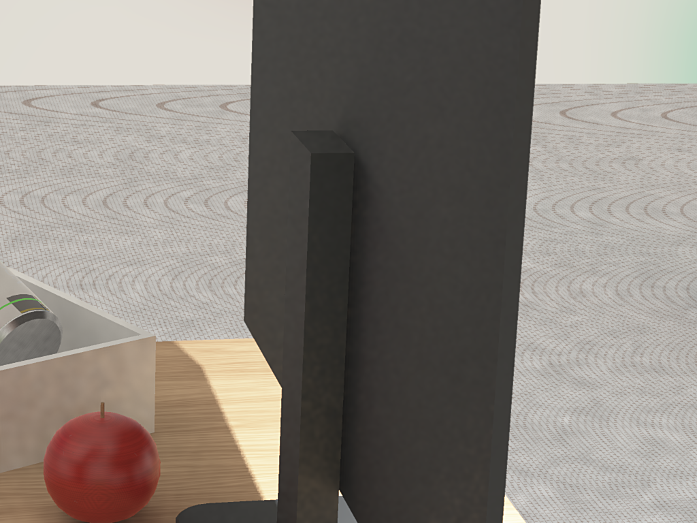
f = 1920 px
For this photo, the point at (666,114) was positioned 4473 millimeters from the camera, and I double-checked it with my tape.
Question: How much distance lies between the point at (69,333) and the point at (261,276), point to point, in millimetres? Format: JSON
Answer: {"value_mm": 142}

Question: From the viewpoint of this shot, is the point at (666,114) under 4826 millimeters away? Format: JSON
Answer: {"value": true}

